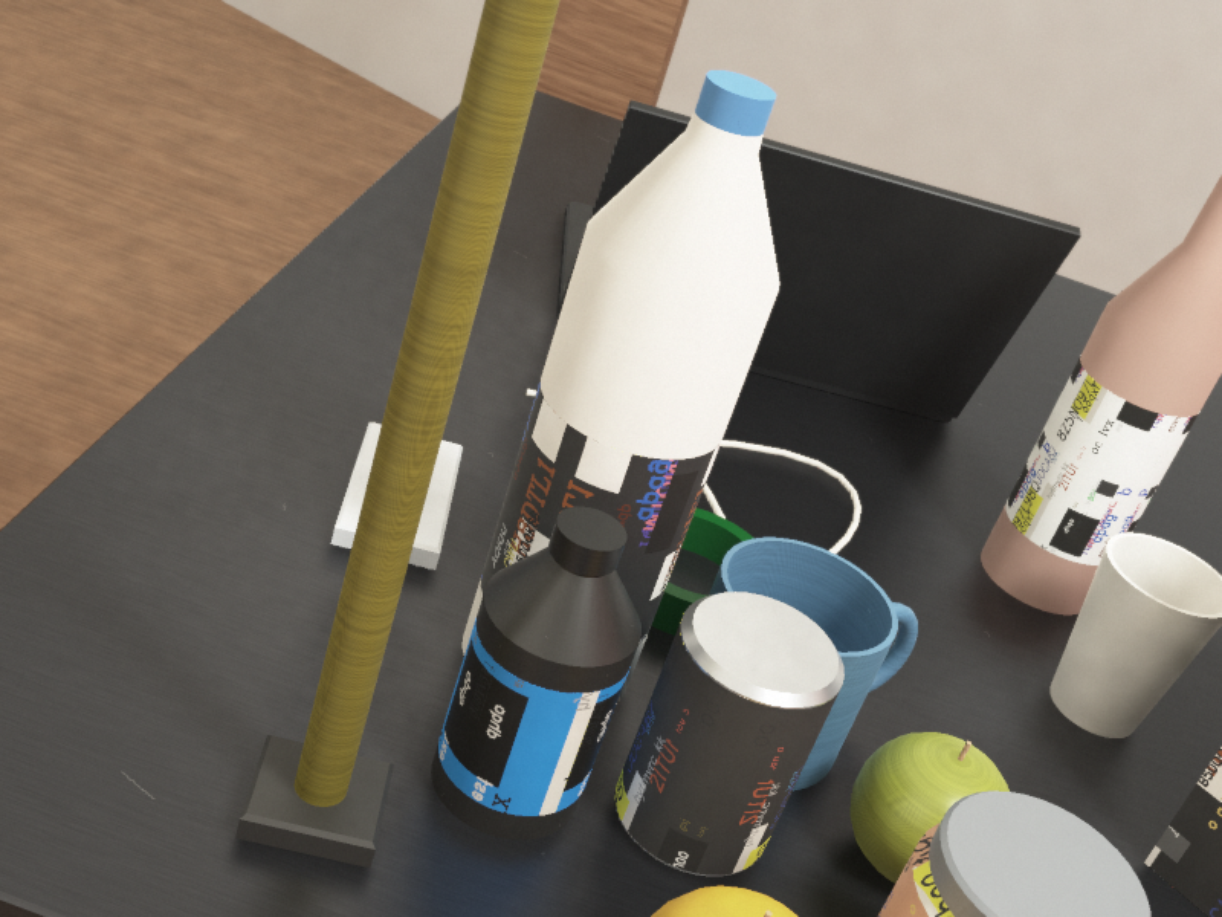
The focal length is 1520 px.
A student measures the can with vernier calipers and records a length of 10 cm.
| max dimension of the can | 10 cm |
